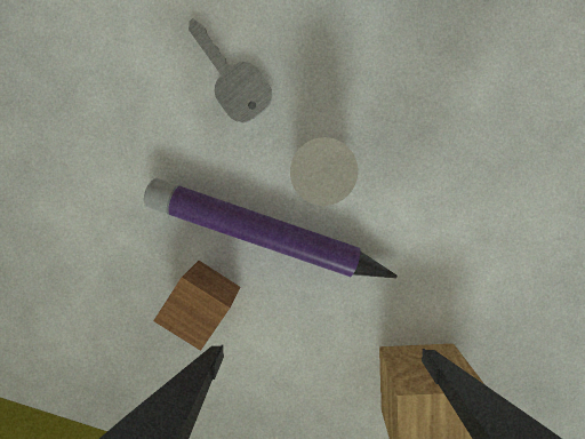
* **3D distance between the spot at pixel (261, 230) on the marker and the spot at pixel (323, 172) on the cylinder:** 4.9 cm
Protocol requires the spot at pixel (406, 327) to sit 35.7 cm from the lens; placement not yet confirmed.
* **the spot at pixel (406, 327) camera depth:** 19.4 cm
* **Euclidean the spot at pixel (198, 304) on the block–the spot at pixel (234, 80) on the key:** 10.8 cm
